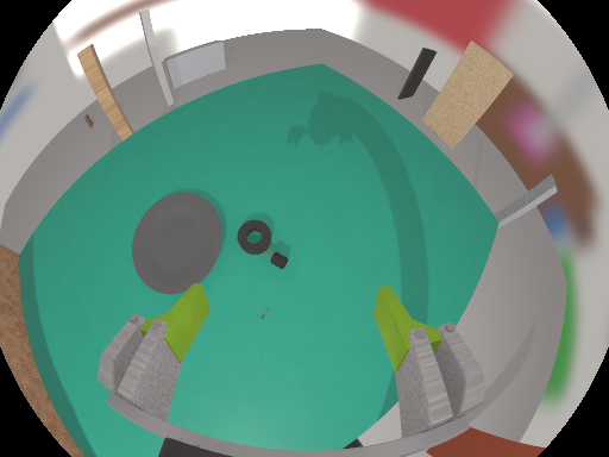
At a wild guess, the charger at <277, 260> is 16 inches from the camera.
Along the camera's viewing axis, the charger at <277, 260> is 14.2 inches out.
